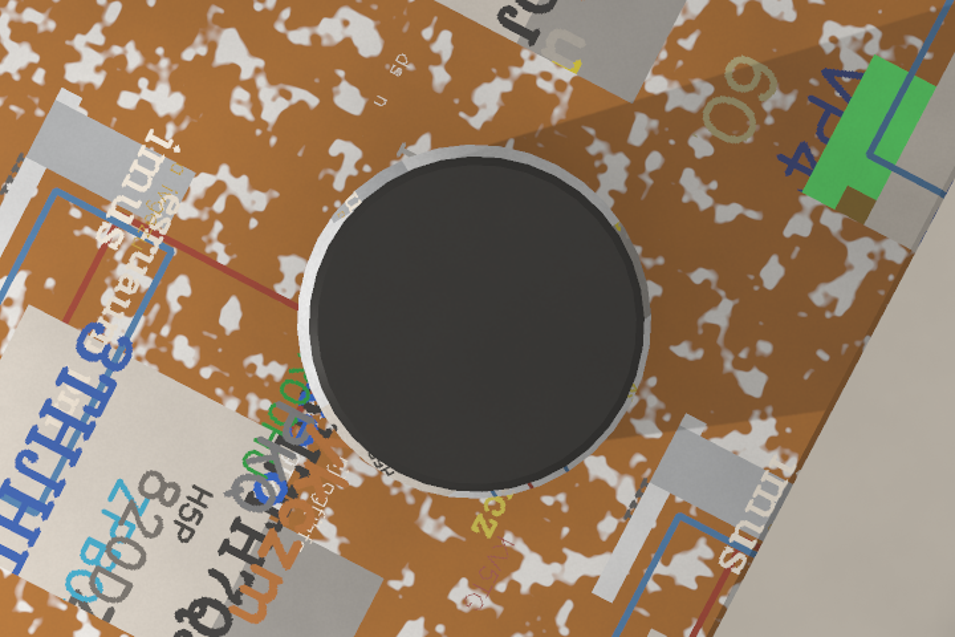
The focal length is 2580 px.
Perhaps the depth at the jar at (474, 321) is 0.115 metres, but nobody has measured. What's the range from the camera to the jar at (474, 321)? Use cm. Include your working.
Real size ≈ 8.2 cm
Endpoints: (316, 400), (630, 243)
Apparent size = sqrt((630 - 316)^2 + (400 - 243)^2) = 351 px
Distance from the camera = focal length * real size / apparent size = 2580 * 8.2 / 351 = 60.3 cm
